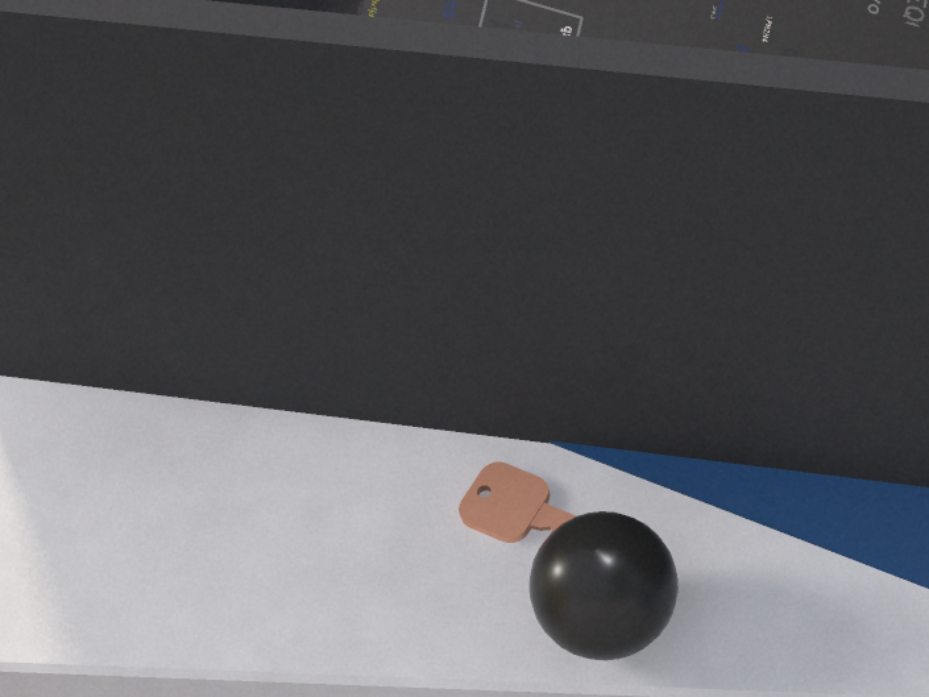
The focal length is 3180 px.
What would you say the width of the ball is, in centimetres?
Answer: 3.9 cm.
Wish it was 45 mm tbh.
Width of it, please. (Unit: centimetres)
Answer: 3.9 cm.
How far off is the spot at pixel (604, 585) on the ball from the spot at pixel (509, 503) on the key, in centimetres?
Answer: 6.7 cm.
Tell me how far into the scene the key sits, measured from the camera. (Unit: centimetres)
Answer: 88.6 cm.
